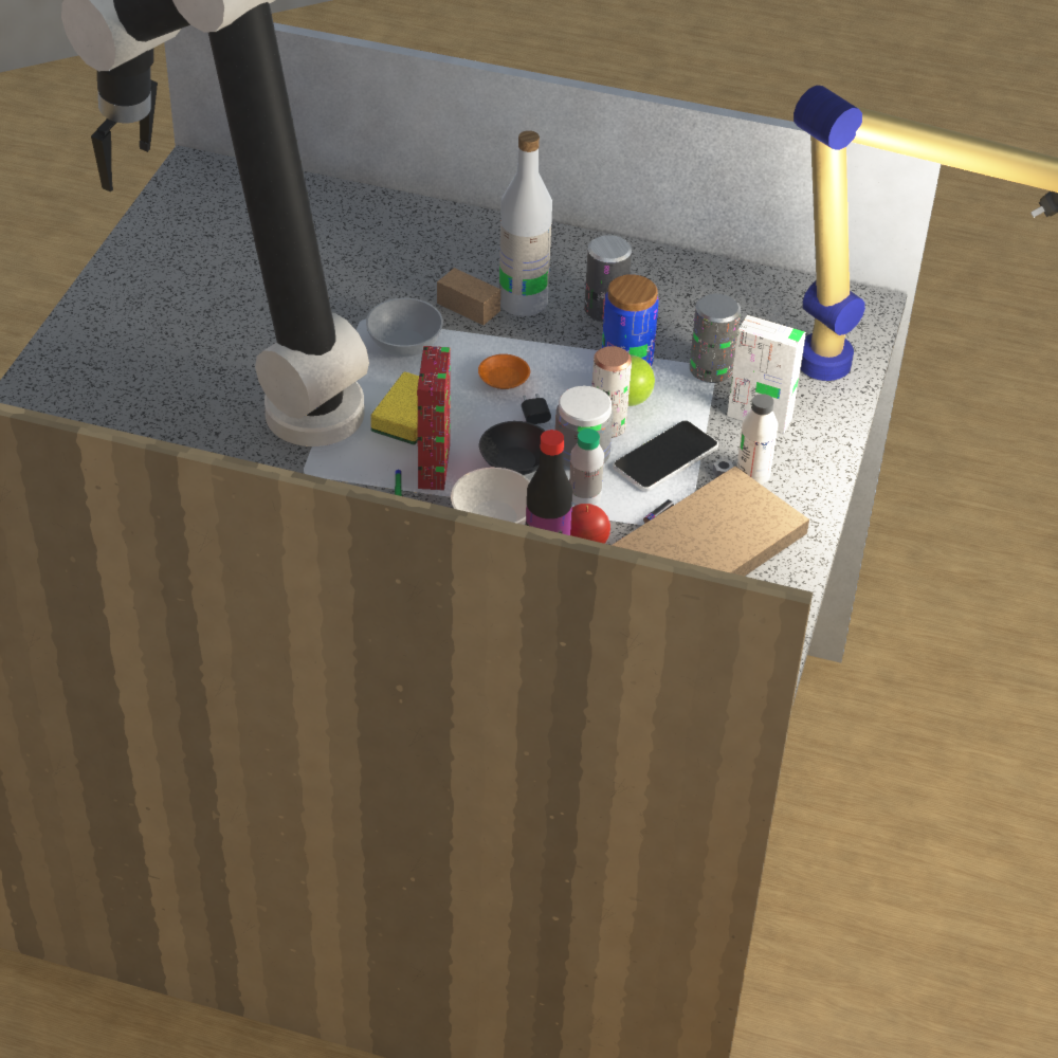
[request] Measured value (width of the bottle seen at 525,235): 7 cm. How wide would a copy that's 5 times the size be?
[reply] 35 cm
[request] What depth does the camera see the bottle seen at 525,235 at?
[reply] 297 cm
